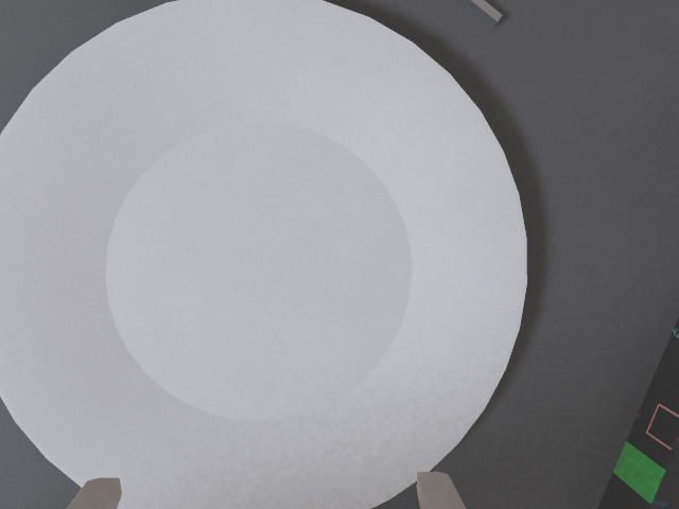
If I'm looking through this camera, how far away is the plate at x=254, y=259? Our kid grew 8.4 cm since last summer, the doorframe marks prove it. Measured from the camera, the plate at x=254, y=259 is 31.1 cm away.
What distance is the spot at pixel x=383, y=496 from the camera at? The depth at the spot at pixel x=383, y=496 is 32.3 cm.
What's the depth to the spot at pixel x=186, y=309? The camera is separated from the spot at pixel x=186, y=309 by 31 cm.
